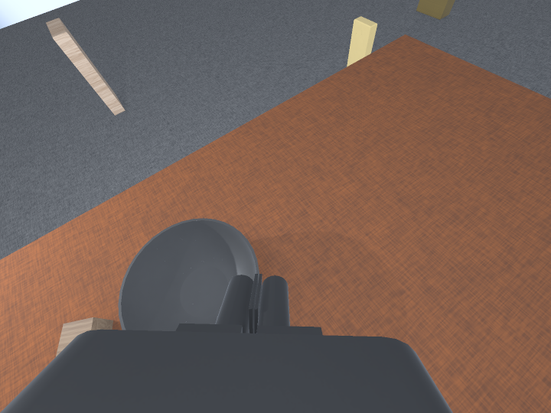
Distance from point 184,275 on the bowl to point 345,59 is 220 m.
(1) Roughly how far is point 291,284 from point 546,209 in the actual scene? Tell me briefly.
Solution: ~34.8 cm
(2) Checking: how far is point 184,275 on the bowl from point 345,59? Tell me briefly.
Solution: It looks closer to 217.2 cm, so I'd double-check that 220 m.
